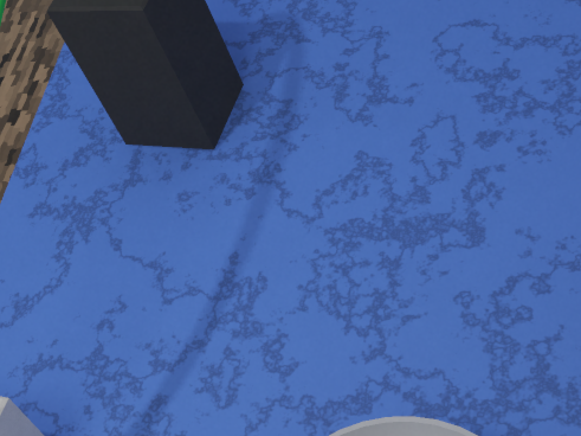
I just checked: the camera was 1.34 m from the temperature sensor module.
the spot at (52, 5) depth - 0.71 m
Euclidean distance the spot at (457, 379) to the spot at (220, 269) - 0.18 m
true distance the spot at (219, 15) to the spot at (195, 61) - 0.14 m
